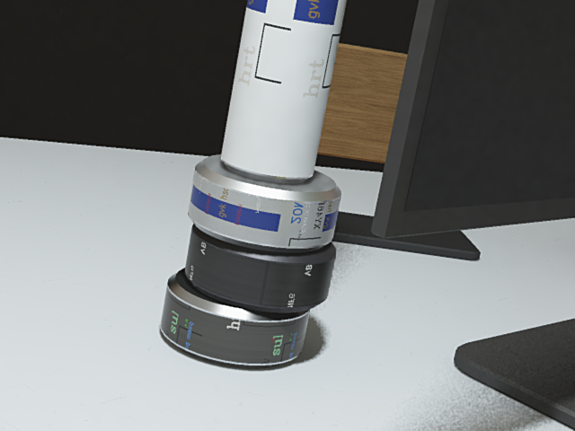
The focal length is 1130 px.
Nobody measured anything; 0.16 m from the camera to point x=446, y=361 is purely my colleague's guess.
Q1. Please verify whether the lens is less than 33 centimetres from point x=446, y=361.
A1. no

